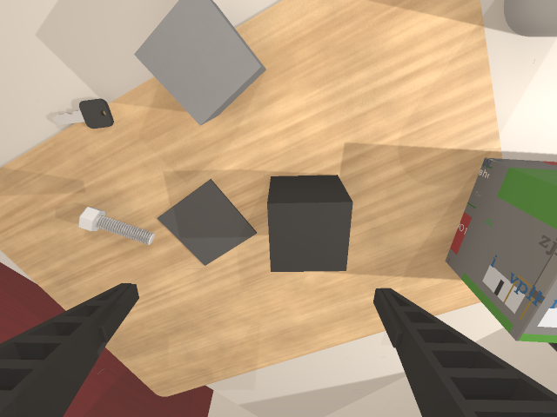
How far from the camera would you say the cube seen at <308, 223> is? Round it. It's 0.19 m away.
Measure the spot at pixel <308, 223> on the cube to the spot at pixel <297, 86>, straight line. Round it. Approximately 0.1 m.
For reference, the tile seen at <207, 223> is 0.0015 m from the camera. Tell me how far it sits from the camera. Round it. About 0.25 m, going by the photo. Is 0.0015 m a typo?
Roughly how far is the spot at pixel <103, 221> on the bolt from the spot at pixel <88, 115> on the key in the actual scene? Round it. Approximately 0.09 m.
